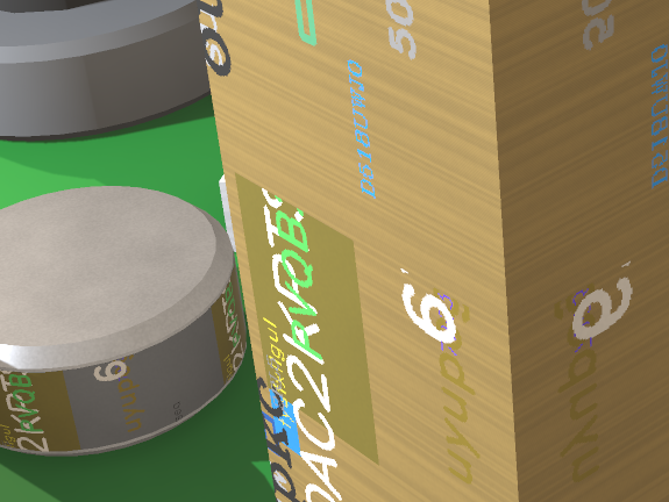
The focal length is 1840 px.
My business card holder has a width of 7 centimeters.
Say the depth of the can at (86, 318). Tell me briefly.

Maybe 46 centimeters.

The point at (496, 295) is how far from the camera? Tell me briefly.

Around 25 centimeters.

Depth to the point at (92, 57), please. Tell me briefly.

About 60 centimeters.

